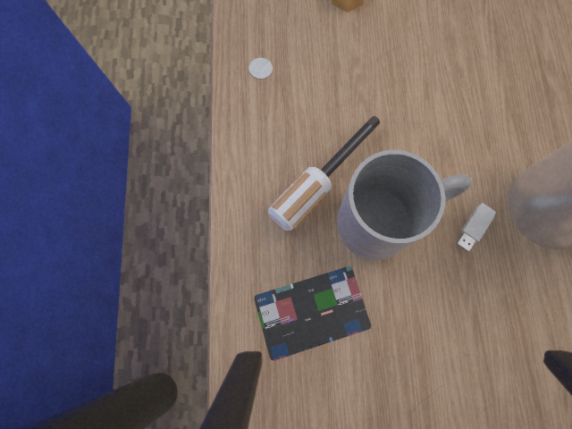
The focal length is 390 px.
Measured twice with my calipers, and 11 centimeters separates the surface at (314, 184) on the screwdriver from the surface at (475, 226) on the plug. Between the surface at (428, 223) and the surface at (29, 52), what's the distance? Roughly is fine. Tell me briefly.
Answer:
I get 54 centimeters.
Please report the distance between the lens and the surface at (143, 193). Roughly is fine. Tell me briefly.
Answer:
The camera is 78 centimeters from the surface at (143, 193).
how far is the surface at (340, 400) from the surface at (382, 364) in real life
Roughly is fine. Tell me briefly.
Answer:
3 centimeters
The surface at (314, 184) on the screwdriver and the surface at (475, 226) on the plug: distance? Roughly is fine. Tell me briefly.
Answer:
I'll go with the given 11 centimeters.
